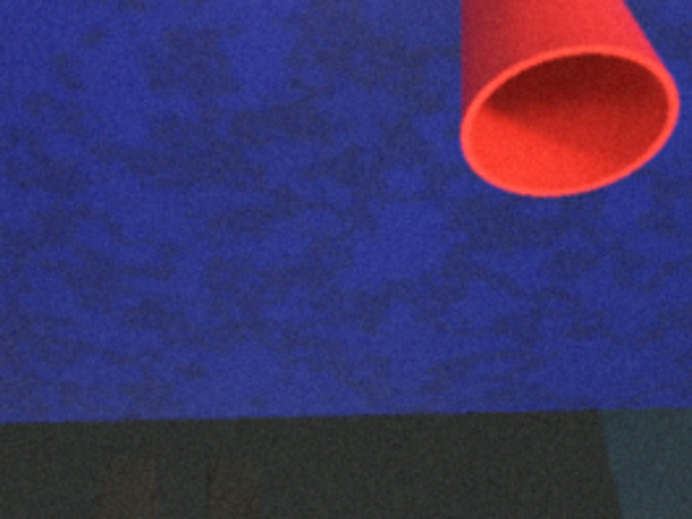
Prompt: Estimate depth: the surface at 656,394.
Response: The distance from the camera to the surface at 656,394 is 71.1 cm.

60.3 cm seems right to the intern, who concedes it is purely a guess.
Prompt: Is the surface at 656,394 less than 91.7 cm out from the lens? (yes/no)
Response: Yes.

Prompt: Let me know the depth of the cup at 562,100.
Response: The z-distance from the camera to the cup at 562,100 is 36.5 cm.

